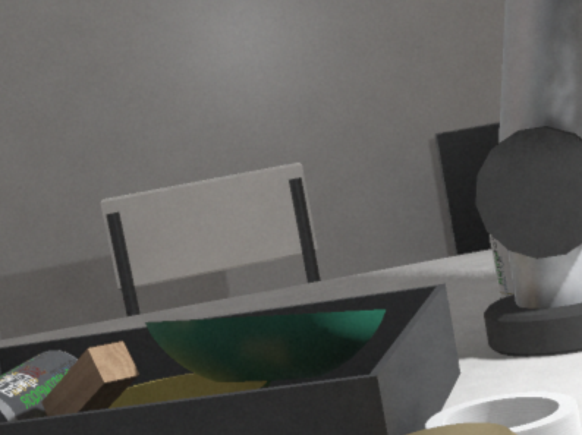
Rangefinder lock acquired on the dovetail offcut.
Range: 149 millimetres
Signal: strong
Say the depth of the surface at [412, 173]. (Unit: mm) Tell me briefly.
Estimated at 4159 millimetres.
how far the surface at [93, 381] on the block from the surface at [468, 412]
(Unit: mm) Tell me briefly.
Looks like 251 millimetres.
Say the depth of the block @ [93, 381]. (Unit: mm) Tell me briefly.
I'd say 952 millimetres.
